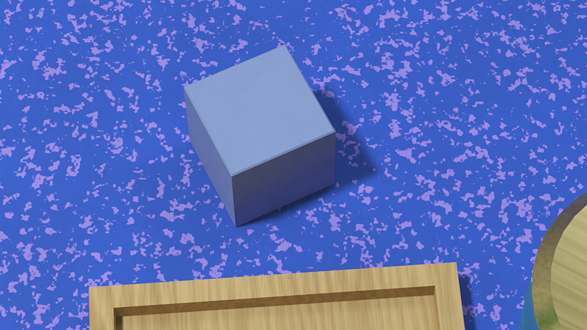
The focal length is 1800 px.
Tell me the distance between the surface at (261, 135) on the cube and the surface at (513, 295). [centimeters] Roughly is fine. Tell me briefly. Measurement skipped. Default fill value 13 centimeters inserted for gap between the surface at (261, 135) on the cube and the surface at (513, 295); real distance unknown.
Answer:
I get 9 centimeters.
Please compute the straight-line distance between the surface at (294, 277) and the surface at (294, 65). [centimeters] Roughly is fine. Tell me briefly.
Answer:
The distance is about 7 centimeters.
